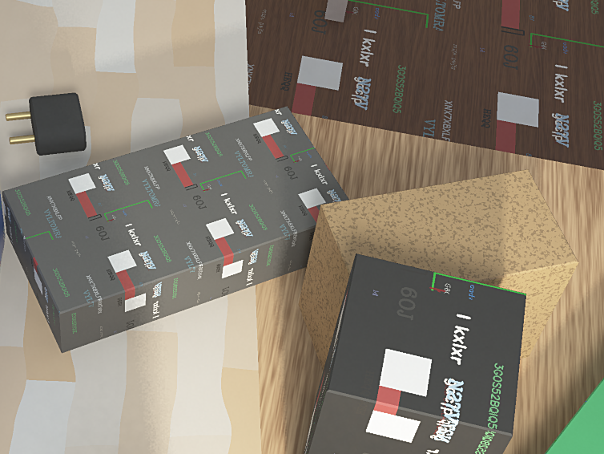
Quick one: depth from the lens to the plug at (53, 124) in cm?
70.3
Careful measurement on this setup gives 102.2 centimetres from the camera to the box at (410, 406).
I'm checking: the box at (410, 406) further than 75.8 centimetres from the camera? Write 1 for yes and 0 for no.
1
